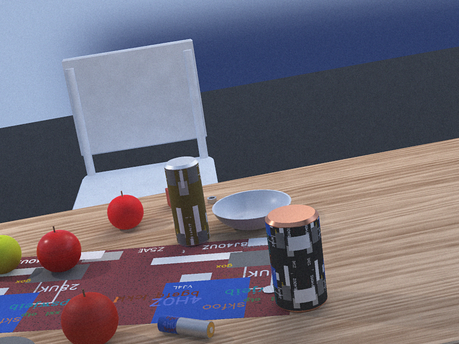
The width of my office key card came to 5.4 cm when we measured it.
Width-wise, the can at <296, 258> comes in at 6.4 cm.
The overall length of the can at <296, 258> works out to 13.3 cm.
